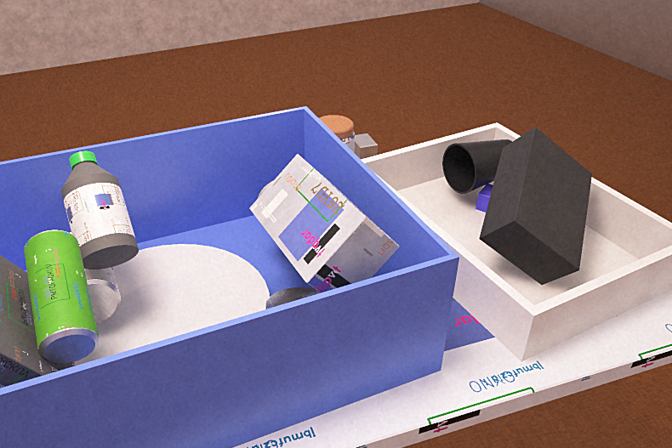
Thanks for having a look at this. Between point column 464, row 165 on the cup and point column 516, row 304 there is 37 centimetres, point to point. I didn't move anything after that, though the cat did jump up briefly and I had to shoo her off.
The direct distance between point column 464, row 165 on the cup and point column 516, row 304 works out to 37 centimetres.
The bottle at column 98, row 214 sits 71 centimetres from the camera.
